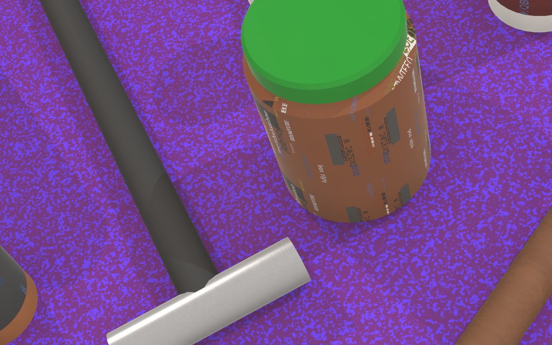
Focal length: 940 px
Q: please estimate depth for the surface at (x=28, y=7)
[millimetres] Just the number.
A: 685
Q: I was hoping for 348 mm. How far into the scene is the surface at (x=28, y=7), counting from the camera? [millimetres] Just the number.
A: 685
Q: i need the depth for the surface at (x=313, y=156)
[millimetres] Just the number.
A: 474
